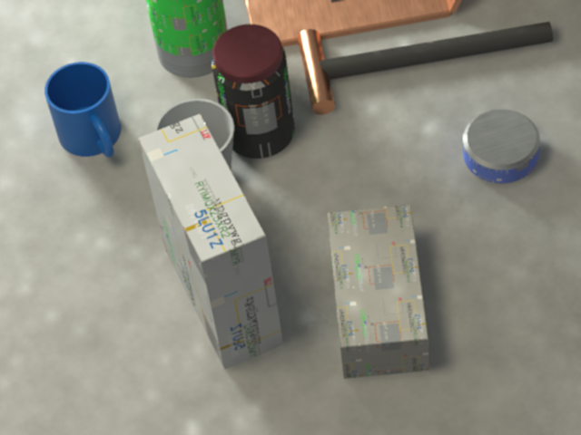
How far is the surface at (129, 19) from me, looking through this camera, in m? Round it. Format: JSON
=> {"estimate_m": 2.1}
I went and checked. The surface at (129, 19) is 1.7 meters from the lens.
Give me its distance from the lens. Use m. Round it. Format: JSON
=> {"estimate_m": 1.7}
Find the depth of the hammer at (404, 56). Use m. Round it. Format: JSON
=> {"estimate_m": 1.6}
